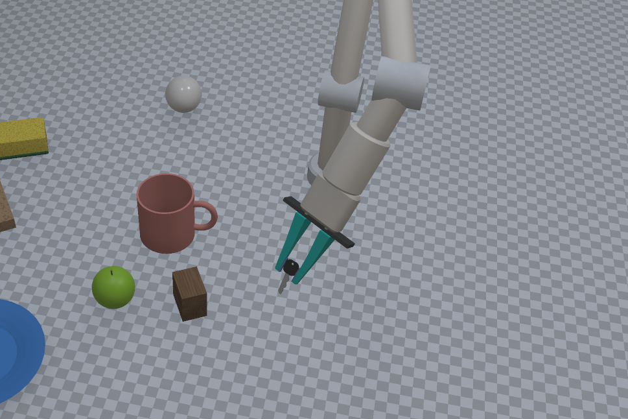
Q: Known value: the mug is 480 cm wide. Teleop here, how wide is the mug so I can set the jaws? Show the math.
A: 480 cm can't be right, so I'll go by the picture.
Distance: about 130.6 cm
Endpoints: (139, 186), (193, 239)
Size in pixels = sqrt((193 - 139)^2 + (239 - 186)^2) = 76 px
Focal length: about 840 px
Real size = distance * size in pixels / focal length = 130.6 * 76 / 840 = 11.8 cm
